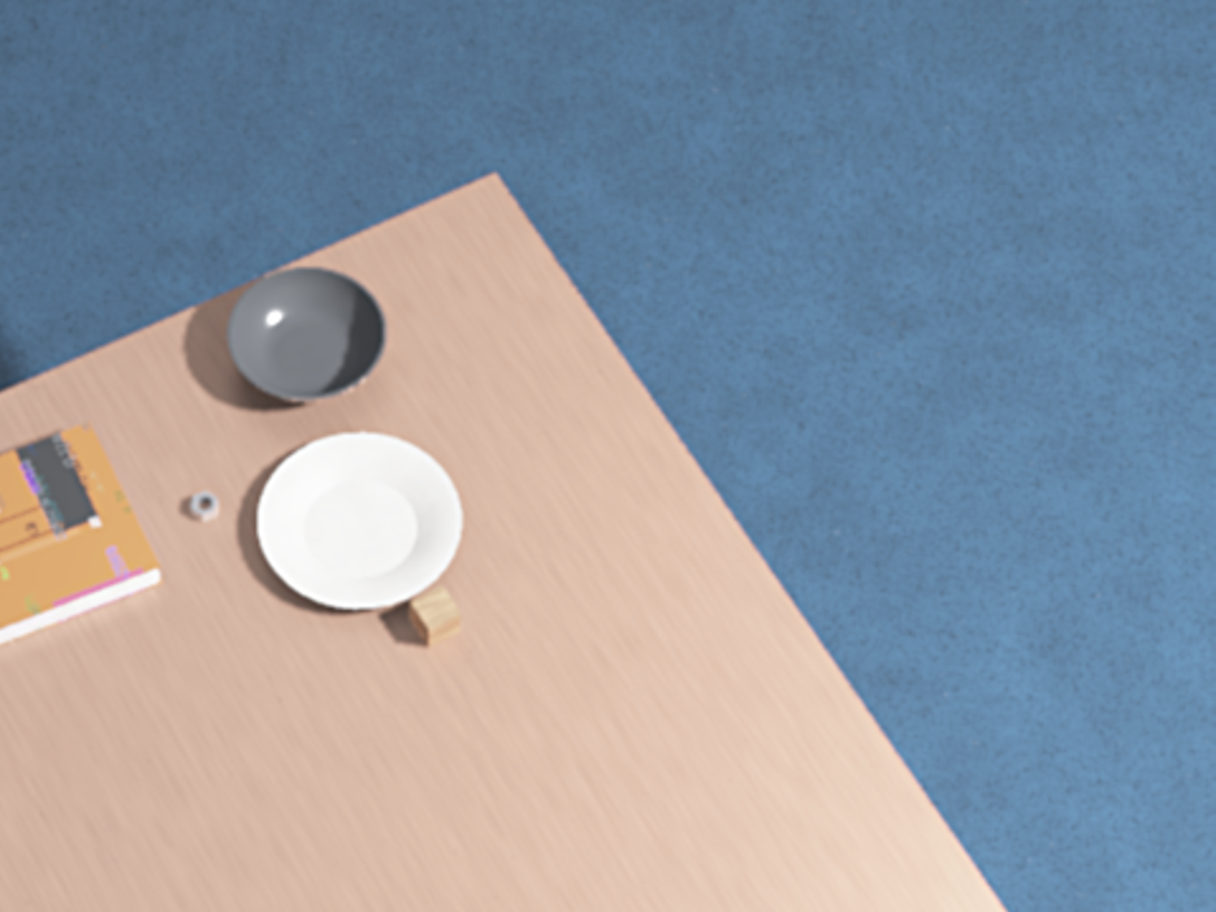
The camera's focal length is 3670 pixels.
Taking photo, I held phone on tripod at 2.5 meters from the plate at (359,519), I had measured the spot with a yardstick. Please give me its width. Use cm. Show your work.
Distance from the camera ≈ 250.0 cm (your figure)
Opposite edges: (260, 520), (460, 520)
Span in pixels = 460 - 260 = 200 px
Actual span = distance from the camera * span in pixels / focal length = 250.0 * 200 / 3670 = 13.6 cm
